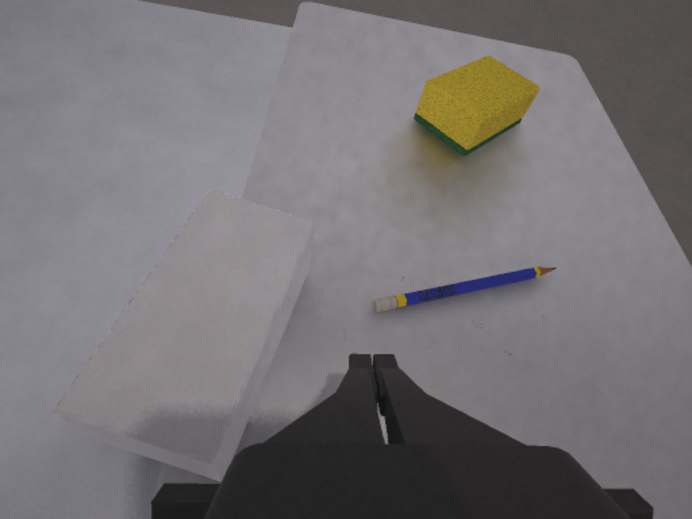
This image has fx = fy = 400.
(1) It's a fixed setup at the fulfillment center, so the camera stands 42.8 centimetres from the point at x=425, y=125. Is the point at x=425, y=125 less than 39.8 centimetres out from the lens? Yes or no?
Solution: No.
